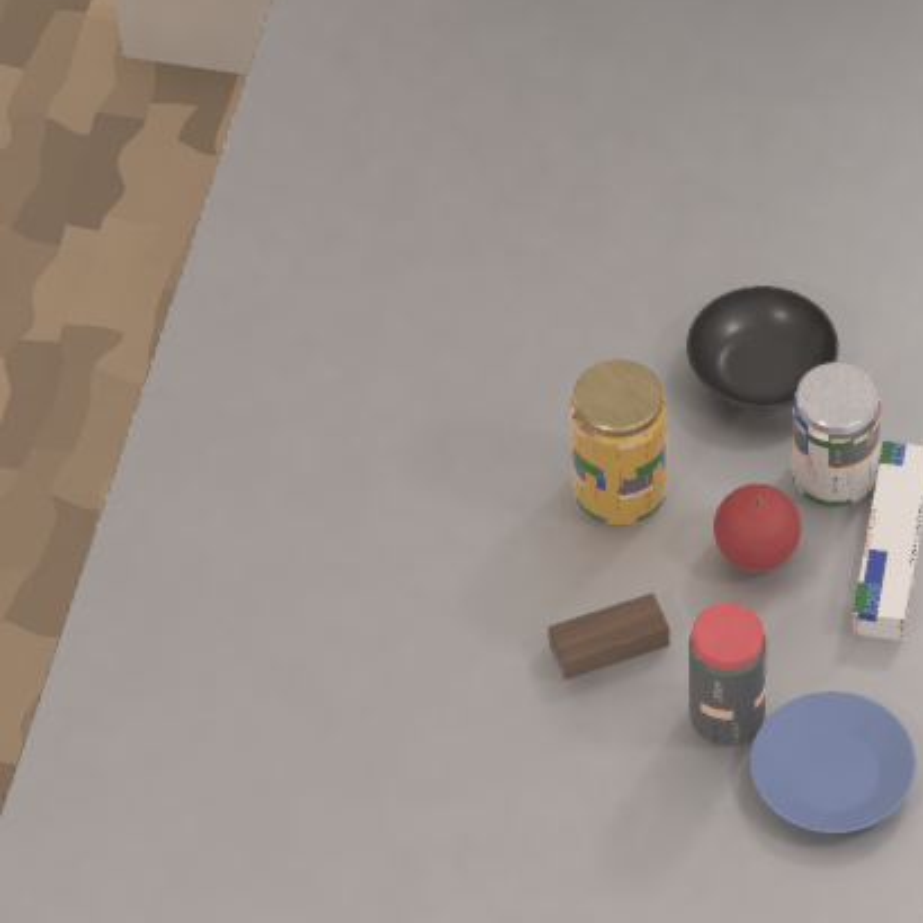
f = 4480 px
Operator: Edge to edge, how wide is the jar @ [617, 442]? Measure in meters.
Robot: 0.09
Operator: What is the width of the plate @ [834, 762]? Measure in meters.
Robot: 0.15
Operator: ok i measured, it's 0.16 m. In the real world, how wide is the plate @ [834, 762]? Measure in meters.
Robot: 0.16
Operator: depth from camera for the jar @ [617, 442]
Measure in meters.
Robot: 4.43
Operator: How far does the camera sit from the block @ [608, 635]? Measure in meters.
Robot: 4.43
